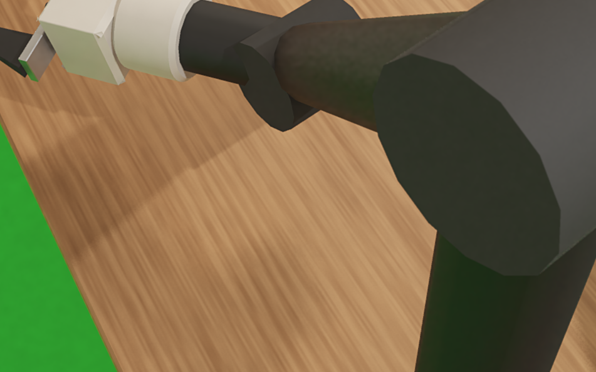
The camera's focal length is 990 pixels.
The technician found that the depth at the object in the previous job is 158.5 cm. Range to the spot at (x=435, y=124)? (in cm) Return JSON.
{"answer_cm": 21.8}
